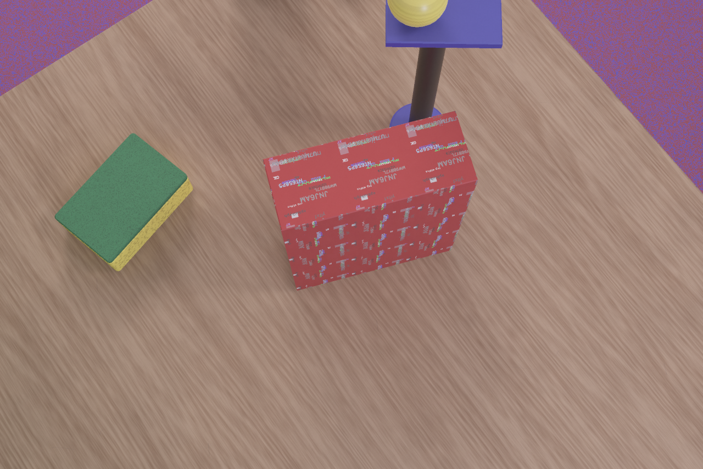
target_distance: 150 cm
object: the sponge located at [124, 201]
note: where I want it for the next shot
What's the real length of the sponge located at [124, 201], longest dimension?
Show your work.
Distance ≈ 88.0 cm
Edge pixels: (85, 245), (164, 157)
Span in the image = √((164 - 85)² + (245 - 157)²) = 118 px
Focal length ≈ 930 px
Actual span = distance × span in the image / focal length = 88.0 × 118 / 930 = 11.2 cm
